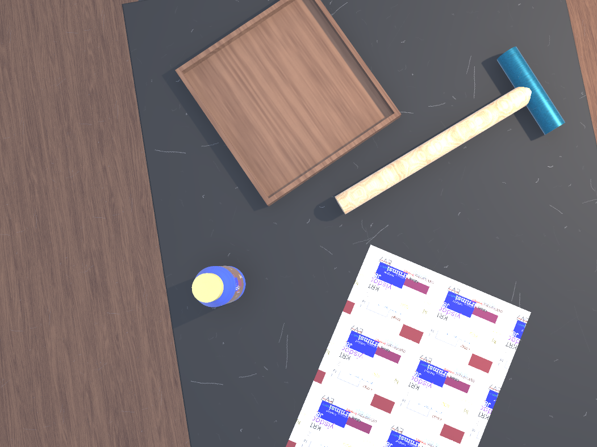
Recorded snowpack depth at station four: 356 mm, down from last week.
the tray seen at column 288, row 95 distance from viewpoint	707 mm
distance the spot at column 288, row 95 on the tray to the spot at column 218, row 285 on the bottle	262 mm
